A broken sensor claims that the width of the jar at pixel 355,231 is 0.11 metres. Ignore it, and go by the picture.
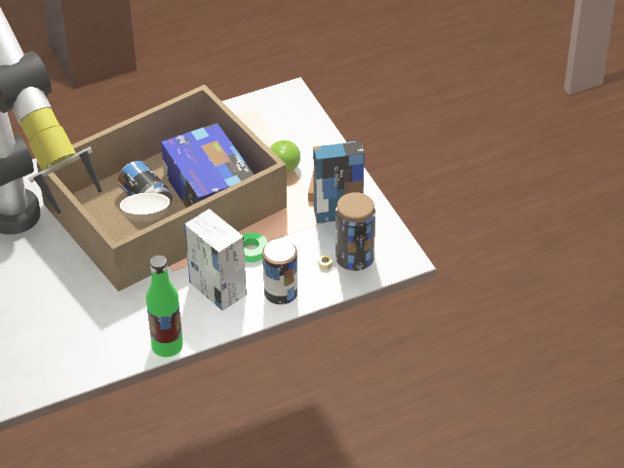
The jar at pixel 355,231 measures 0.08 metres across.
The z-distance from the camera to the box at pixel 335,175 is 3.34 metres.
